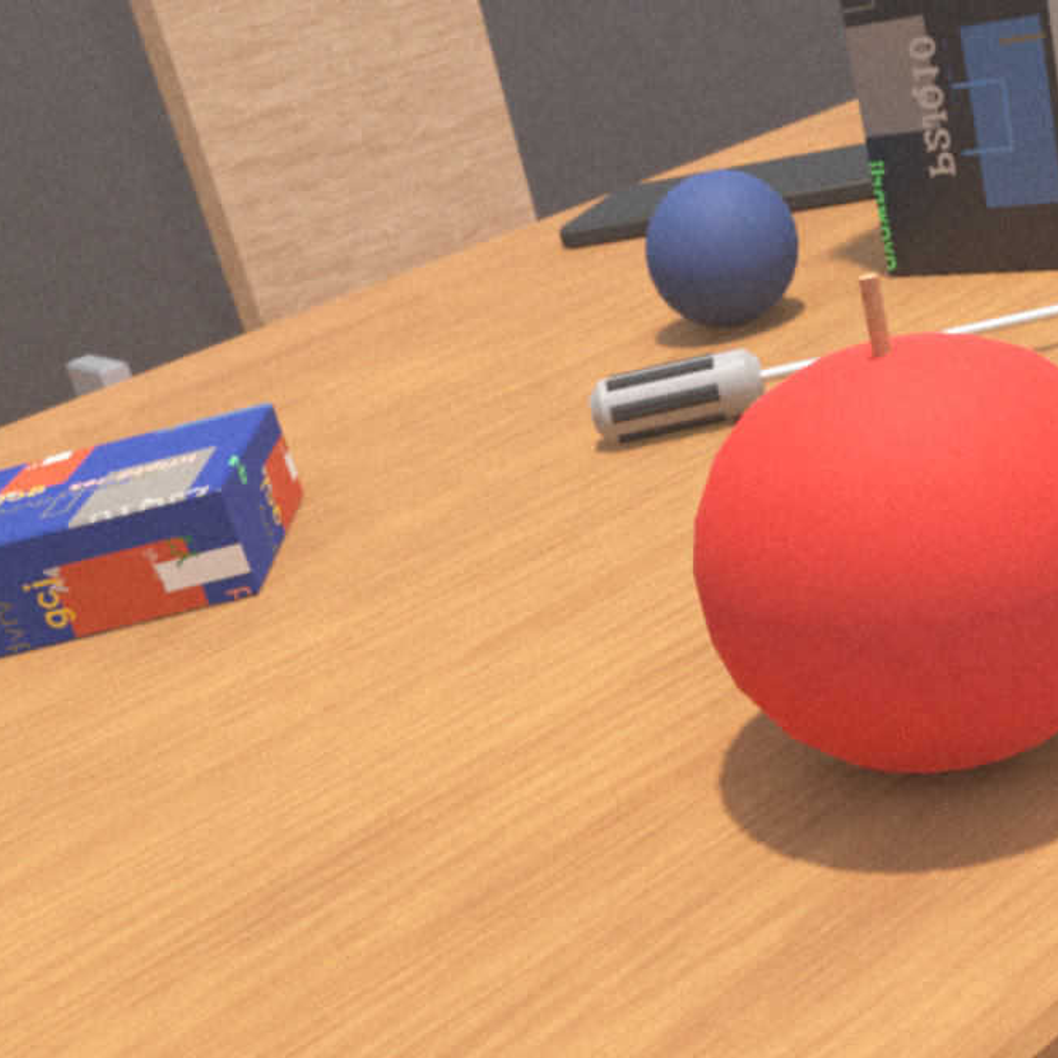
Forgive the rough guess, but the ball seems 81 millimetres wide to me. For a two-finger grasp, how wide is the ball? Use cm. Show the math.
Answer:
Depth ≈ 43.6 cm
Endpoints: (646, 248), (797, 248)
Span in the image = 797 - 646 = 151 px
Focal length ≈ 1600 px
Real span = depth · span in the image / focal length = 43.6 · 151 / 1600 = 4.1 cm
